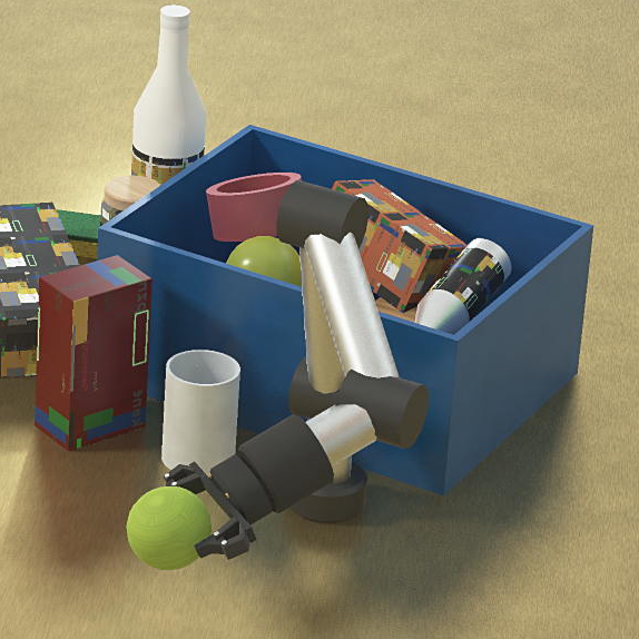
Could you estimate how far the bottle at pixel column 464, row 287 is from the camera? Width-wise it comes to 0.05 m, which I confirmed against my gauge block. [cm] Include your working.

True span: about 5.0 cm (from the question)
Edges: (444, 273), (483, 306)
Apparent span = sqrt((483 - 444)^2 + (306 - 273)^2) = 51 px
Focal length: about 3660 px
Depth = focal length * true span / apparent span = 3660 * 5.0 / 51 = 358.8 cm
